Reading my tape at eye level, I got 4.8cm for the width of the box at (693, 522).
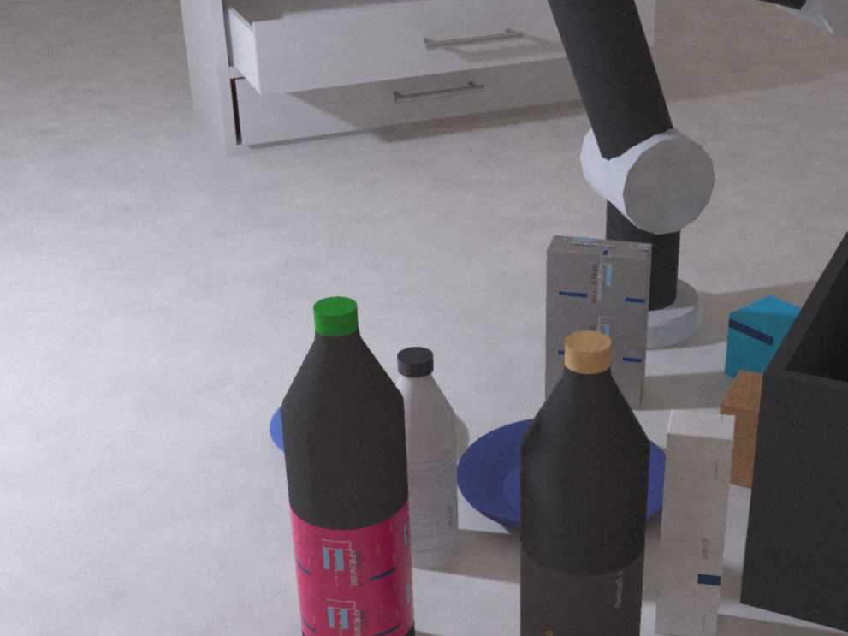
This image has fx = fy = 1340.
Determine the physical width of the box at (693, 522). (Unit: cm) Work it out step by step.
Physical span = 4.8 cm (as stated)
So the width is 4.8 cm.
